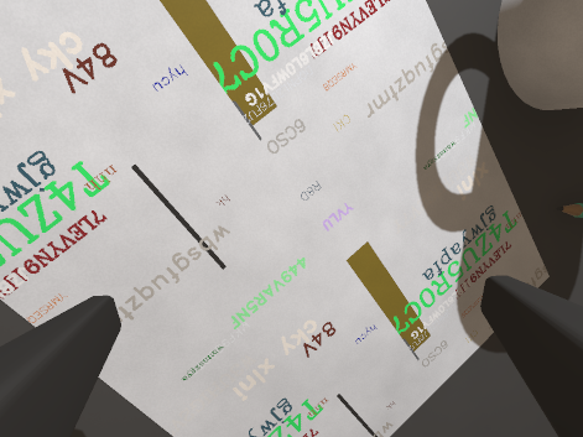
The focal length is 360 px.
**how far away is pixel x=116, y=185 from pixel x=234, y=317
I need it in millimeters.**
74

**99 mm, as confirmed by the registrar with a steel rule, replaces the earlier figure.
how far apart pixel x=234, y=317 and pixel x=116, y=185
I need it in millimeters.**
99

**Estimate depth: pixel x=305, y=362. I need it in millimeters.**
239

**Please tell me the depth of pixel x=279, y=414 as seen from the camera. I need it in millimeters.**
240

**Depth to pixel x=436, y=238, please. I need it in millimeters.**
257

